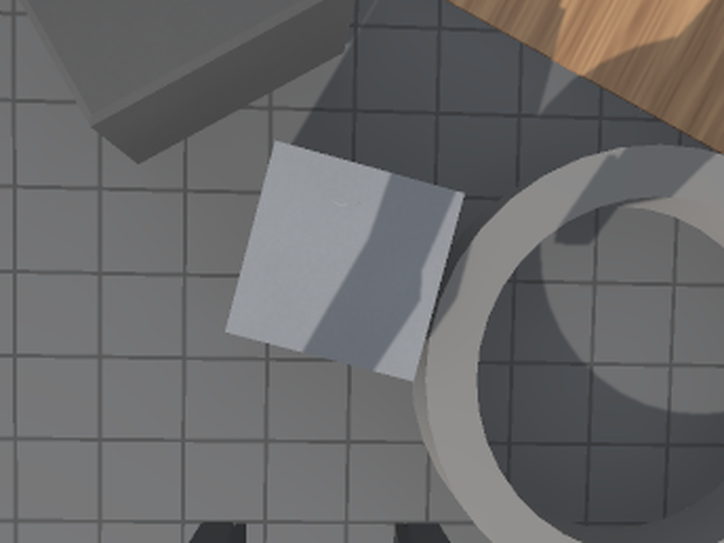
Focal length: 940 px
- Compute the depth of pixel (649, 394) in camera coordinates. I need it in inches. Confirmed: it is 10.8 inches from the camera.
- 10.8 inches
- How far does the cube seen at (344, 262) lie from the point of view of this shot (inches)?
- 8.7 inches
